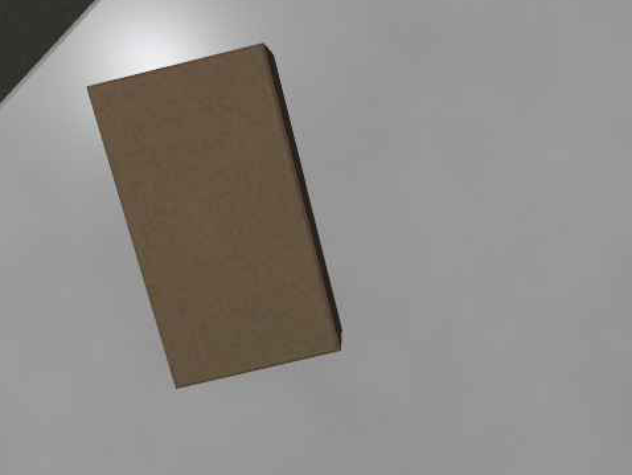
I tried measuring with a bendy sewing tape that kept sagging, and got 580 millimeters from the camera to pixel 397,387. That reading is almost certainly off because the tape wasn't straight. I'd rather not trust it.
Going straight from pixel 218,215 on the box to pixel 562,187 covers 94 millimeters.
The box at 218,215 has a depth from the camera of 158 millimeters.
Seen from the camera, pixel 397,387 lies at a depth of 183 millimeters.
